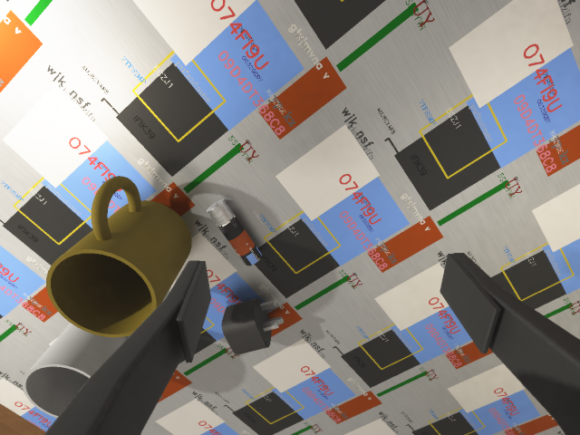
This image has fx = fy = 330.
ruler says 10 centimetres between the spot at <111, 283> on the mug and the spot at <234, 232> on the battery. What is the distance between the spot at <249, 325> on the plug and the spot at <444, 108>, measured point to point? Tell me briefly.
Straight line: 21.4 centimetres.
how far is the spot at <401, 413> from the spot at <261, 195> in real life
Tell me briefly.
28.2 centimetres
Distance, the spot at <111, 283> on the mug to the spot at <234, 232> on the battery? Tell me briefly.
According to the information above, 10 centimetres.
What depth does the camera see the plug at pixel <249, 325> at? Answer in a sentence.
The camera is 26.4 centimetres from the plug at pixel <249, 325>.
